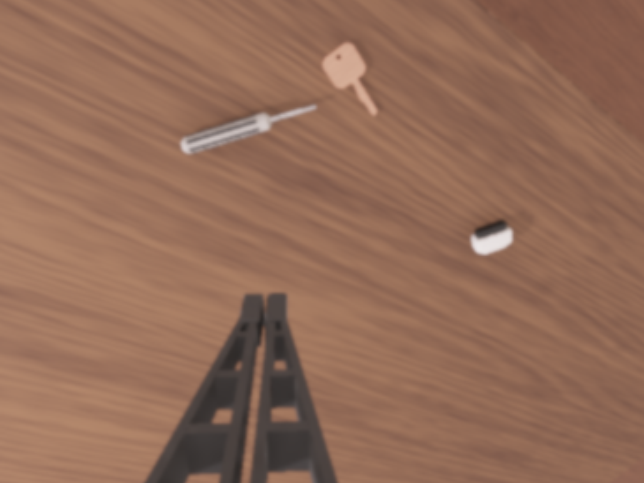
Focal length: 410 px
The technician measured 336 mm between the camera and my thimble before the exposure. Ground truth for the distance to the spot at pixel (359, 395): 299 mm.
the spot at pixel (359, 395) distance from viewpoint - 299 mm
